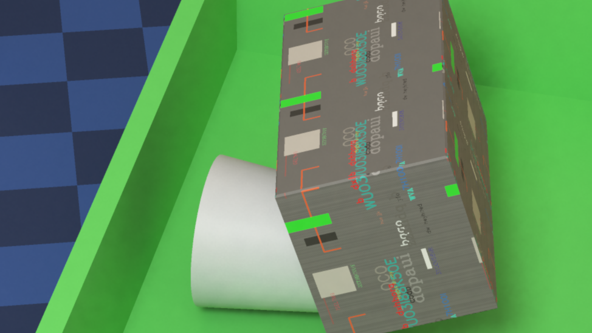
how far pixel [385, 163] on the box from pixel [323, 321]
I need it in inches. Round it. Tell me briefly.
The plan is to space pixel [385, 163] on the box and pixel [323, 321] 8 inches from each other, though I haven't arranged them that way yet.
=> Approximately 3 inches.
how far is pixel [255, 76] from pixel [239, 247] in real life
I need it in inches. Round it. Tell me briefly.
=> ~7 inches
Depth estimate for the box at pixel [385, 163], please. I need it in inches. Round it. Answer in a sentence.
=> It's roughly 41 inches from the lens.
